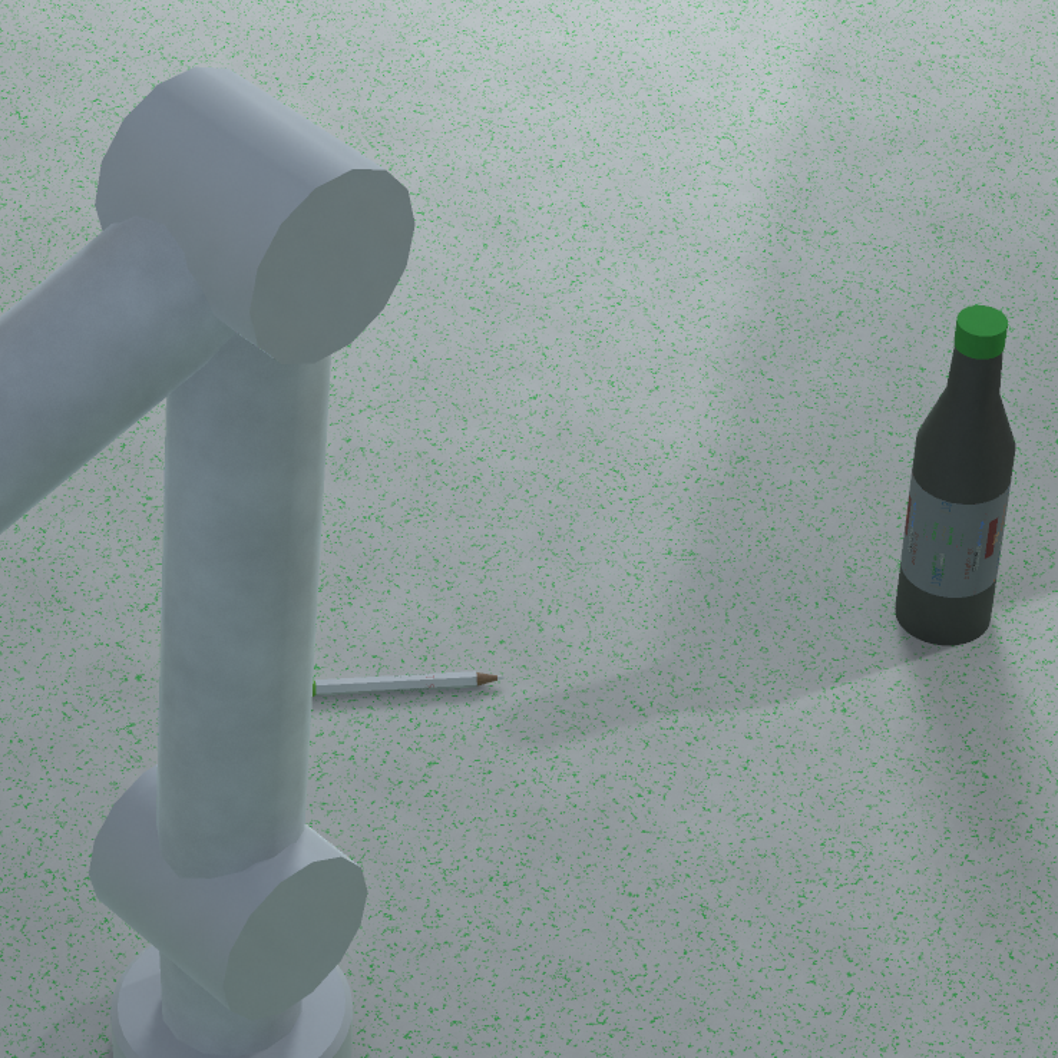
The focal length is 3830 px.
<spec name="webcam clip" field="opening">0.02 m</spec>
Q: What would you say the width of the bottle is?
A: 0.06 m
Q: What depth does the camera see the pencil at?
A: 2.32 m
